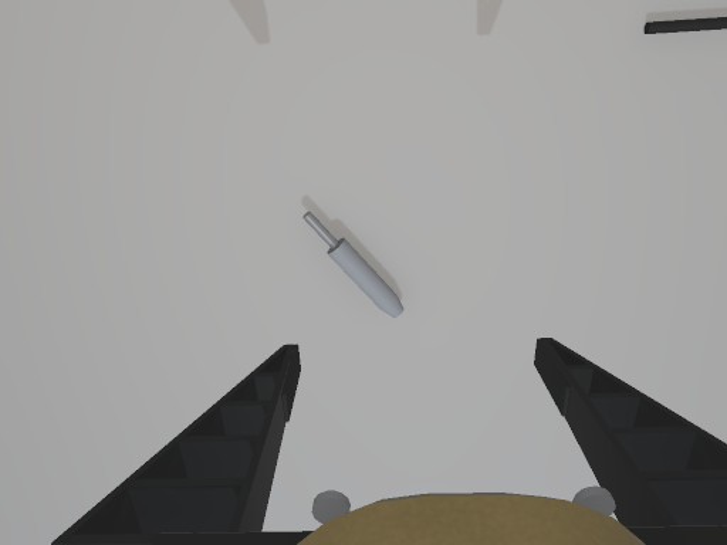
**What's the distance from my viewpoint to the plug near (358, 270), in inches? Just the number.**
7.7

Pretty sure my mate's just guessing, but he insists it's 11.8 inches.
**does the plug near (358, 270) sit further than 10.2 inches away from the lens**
no

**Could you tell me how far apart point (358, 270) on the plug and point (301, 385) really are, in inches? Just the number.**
2.9

